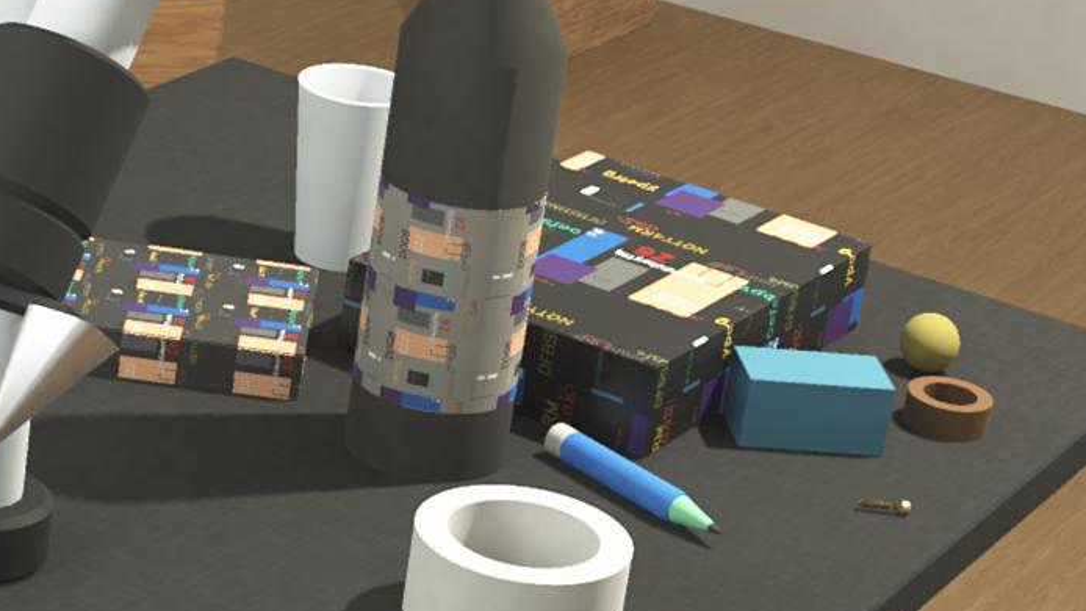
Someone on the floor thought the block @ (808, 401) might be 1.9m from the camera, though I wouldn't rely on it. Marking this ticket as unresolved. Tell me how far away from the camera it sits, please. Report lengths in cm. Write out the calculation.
Real size ≈ 5.6 cm
Endpoints: (804, 449), (812, 352)
Size in pixels = sqrt((812 - 804)^2 + (449 - 352)^2) = 97 px
Focal length ≈ 3590 px
Depth = focal length * real size / size in pixels = 3590 * 5.6 / 97 = 207.3 cm
